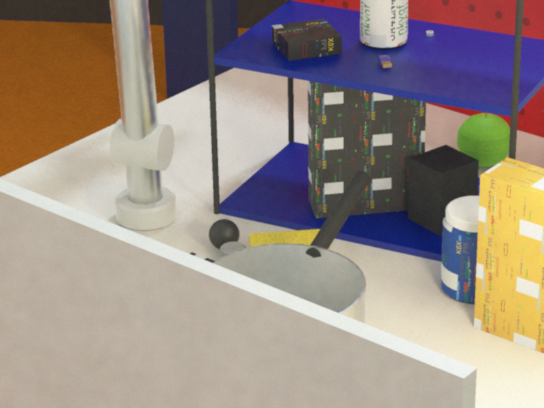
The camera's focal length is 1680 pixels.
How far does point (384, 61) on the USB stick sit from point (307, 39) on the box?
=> About 0.11 m
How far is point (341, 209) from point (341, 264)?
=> About 0.1 m
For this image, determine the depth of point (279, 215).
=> About 2.4 m
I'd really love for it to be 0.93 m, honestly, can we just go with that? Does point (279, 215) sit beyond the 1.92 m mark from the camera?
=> Yes
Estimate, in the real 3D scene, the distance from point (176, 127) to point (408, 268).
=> About 0.58 m
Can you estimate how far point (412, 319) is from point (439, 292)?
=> About 0.08 m
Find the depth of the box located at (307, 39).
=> About 2.3 m
